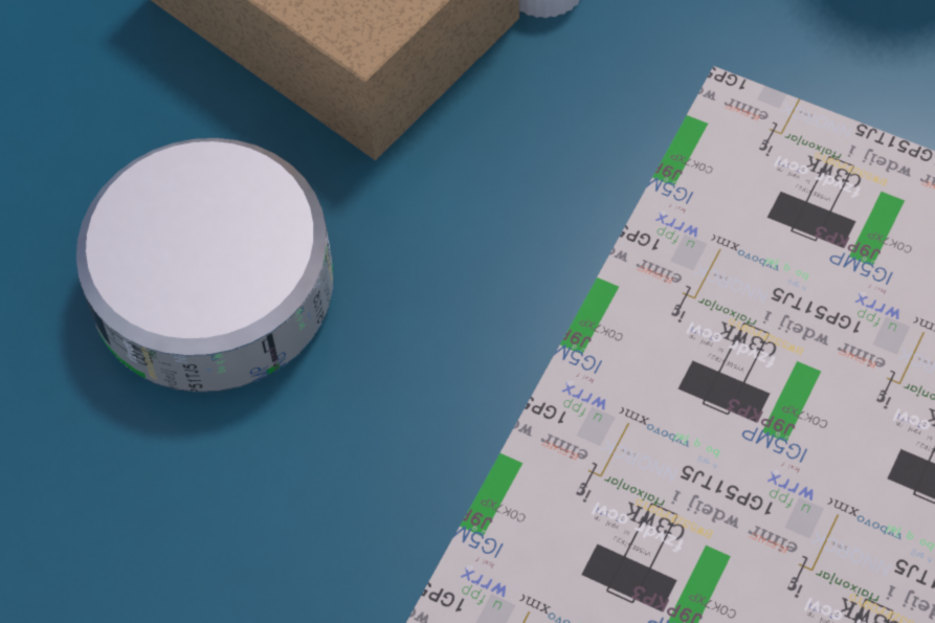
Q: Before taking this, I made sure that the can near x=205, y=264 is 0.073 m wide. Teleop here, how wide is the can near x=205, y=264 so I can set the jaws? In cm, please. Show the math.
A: True size = 7.3 cm, as given
No estimate is needed, so the answer is 7.3 cm.
